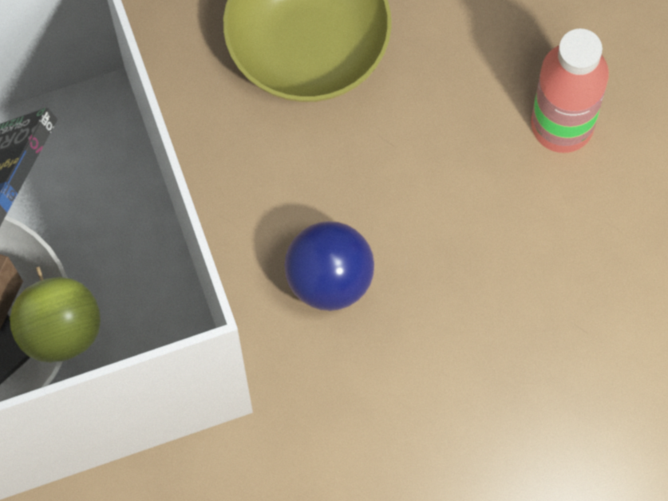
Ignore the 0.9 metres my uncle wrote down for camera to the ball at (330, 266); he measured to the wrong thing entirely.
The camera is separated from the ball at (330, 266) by 1.6 metres.
